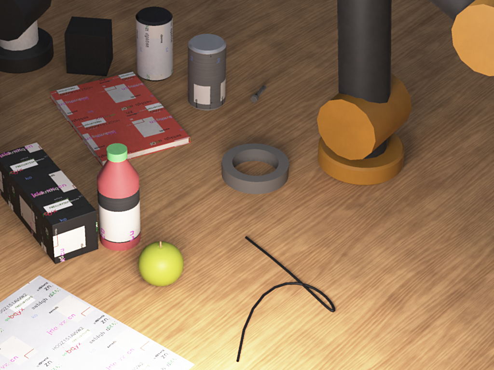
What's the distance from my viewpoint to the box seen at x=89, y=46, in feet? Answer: 7.8 ft.
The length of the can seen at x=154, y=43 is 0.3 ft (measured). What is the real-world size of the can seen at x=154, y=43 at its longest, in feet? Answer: 0.3 ft.
